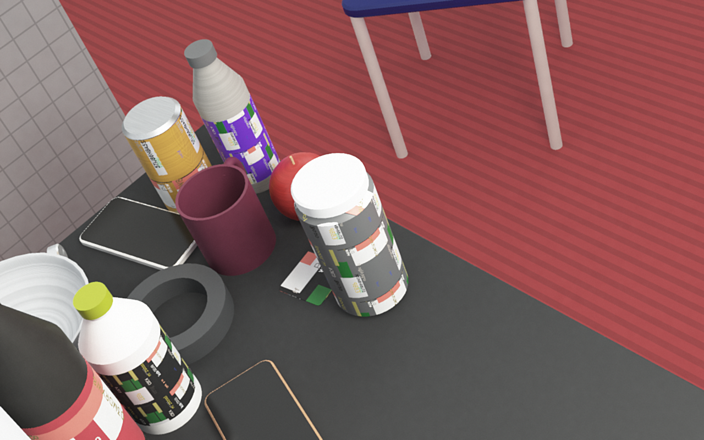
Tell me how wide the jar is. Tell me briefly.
Measured across, the jar comes to 7 cm.
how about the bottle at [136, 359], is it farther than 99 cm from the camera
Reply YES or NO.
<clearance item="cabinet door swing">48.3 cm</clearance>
NO
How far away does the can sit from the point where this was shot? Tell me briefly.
The camera is separated from the can by 105 cm.
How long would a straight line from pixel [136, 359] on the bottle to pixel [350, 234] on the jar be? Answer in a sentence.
The 3D distance between pixel [136, 359] on the bottle and pixel [350, 234] on the jar comes to 20.9 cm.
